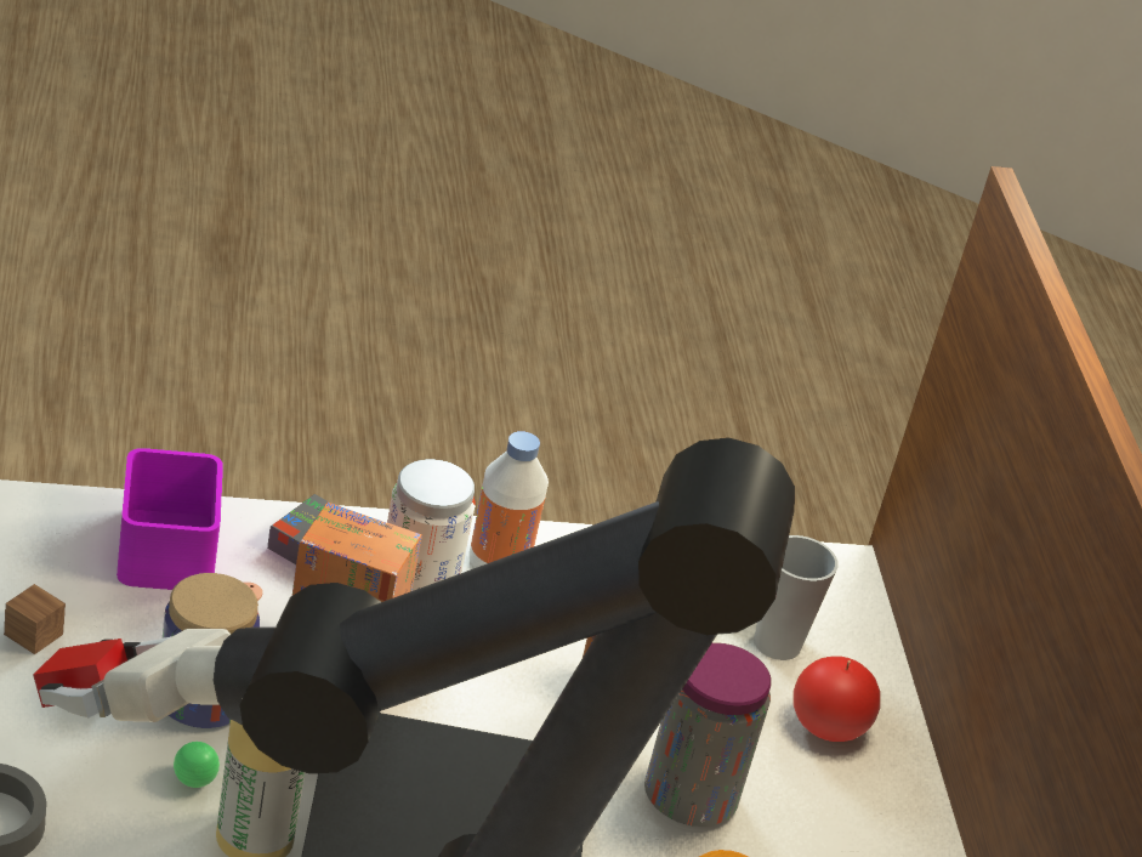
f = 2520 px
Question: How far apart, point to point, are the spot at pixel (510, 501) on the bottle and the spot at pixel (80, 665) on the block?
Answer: About 0.69 m

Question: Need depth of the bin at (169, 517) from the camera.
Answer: About 2.47 m

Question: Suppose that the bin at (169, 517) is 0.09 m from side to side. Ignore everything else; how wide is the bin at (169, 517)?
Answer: 0.09 m

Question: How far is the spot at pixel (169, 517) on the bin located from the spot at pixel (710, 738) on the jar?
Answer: About 0.58 m

